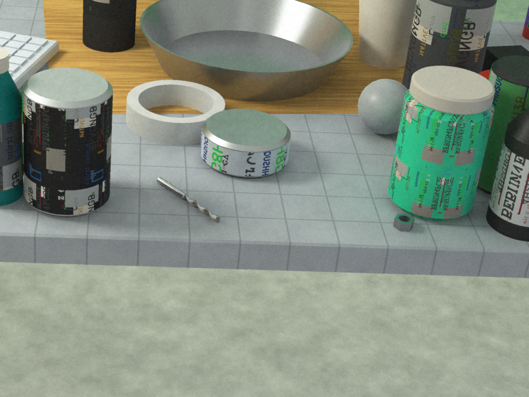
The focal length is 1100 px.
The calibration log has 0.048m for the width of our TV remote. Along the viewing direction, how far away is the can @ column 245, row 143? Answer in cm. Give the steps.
Actual size ≈ 8.3 cm
Edges: (201, 139), (288, 148)
Apparent size = √((288 − 201)² + (148 − 139)²) = 87 px
Depth = focal length × actual size / apparent size = 1100 × 8.3 / 87 = 104.9 cm
